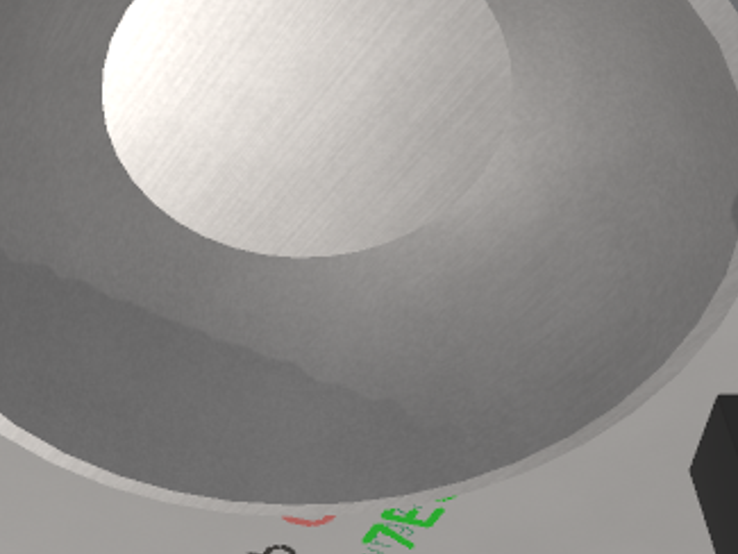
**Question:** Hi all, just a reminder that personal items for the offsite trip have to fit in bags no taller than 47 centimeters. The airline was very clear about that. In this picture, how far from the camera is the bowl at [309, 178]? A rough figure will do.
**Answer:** 16 centimeters

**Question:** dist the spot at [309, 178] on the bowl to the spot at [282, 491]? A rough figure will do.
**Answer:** 5 centimeters

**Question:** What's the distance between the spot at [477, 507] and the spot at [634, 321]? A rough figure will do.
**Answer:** 9 centimeters

